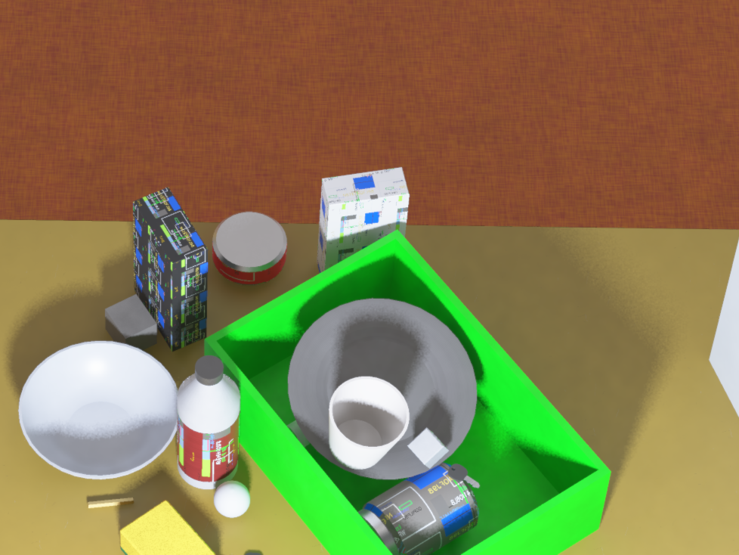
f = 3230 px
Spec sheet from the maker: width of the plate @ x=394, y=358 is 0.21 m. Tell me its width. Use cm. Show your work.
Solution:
True size ≈ 21.0 cm (your figure)
No estimate is needed, so the answer is 21.0 cm.
